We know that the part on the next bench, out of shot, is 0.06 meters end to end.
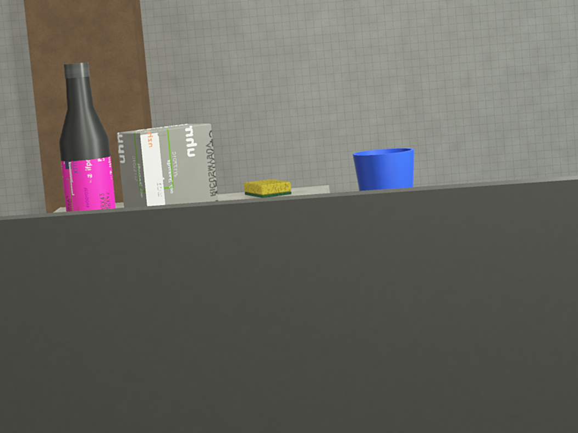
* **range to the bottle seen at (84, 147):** 1.79 meters
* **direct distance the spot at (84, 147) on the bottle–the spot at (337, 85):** 2.65 meters
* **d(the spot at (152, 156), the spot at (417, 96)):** 3.14 meters
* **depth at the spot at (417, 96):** 4.39 meters
